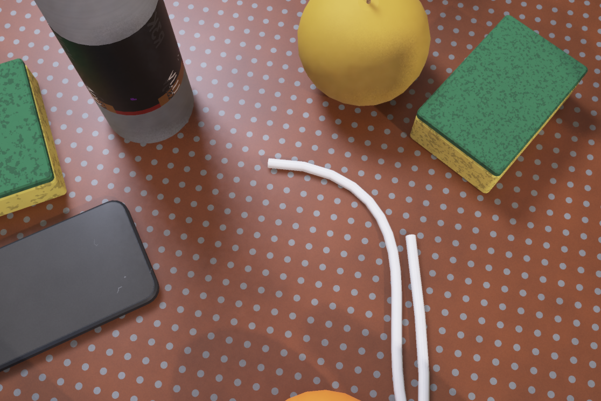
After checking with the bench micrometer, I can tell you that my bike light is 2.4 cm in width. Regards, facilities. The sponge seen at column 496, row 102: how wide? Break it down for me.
Distance ≈ 41.8 cm
Edge pixels: (457, 67), (536, 134)
Apparent size = sqrt((536 - 457)^2 + (134 - 67)^2) = 104 px
Focal length ≈ 680 px
Physical size = distance * apparent size / focal length = 41.8 * 104 / 680 = 6.4 cm
